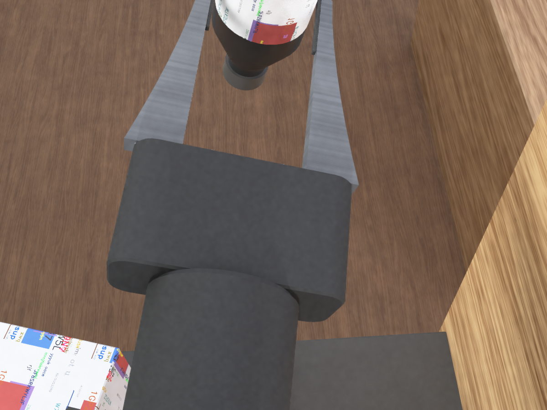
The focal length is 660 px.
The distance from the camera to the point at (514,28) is 113 cm.
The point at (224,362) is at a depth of 26 cm.
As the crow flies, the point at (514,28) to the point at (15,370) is 101 cm.
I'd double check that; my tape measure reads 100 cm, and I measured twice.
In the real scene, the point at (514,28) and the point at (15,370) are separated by 100 cm, point to point.
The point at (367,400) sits 60 cm from the camera.
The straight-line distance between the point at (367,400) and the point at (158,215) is 38 cm.
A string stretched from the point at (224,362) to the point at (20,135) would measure 156 cm.
